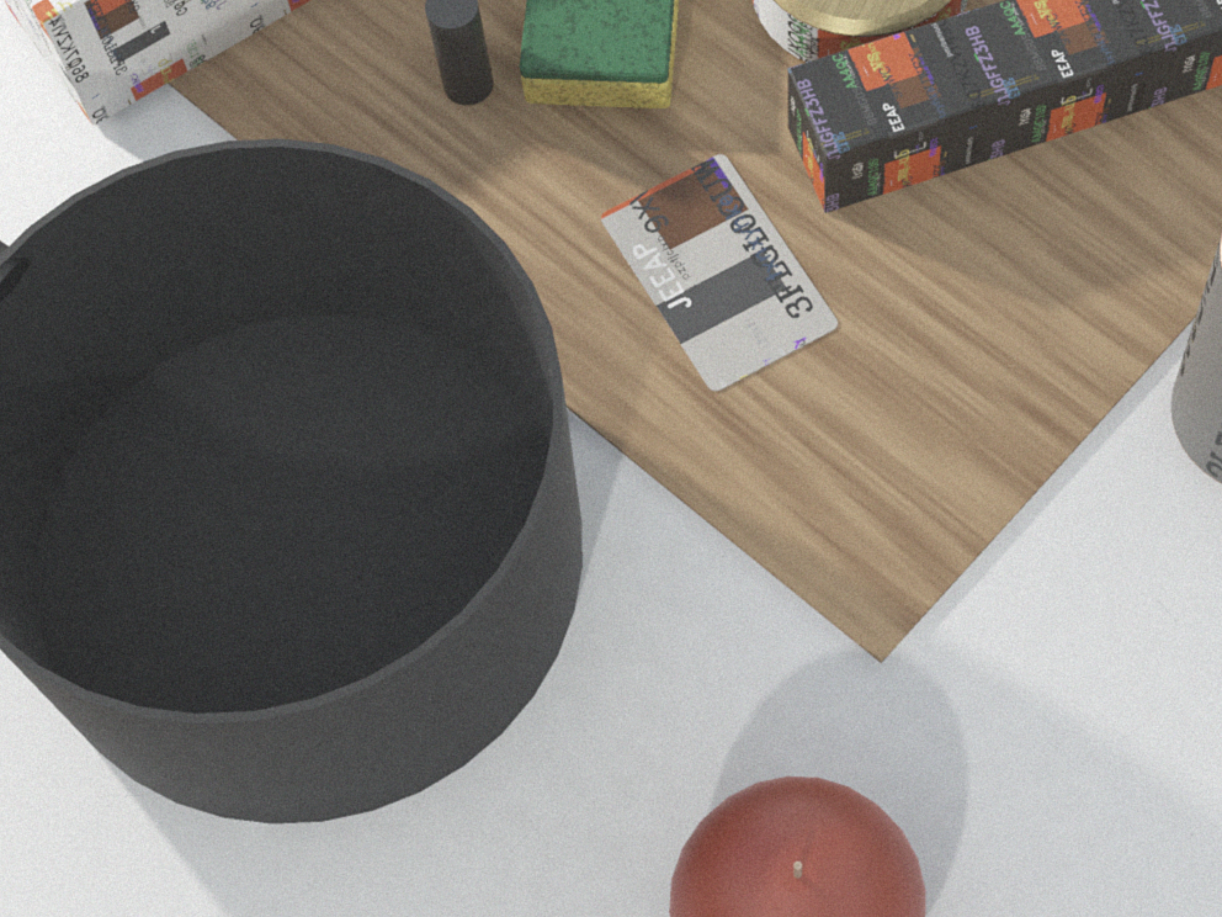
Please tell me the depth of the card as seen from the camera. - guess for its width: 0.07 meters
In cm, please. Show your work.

Physical size ≈ 5.4 cm
Edge pixels: (658, 310), (777, 233)
Size in pixels = √((777 − 658)² + (310 − 233)²) = 142 px
Focal length ≈ 2460 px
Distance = focal length × physical size ÷ size in pixels = 2460 × 5.4 ÷ 142 = 93.5 cm
